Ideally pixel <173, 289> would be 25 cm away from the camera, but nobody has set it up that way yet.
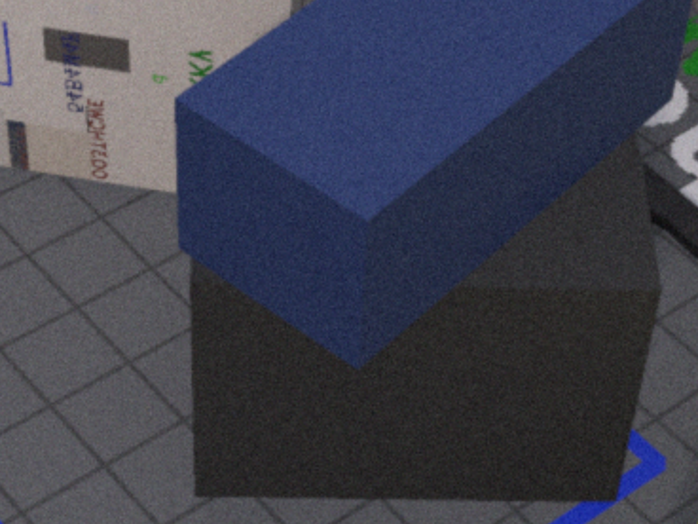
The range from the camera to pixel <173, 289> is 31 cm.
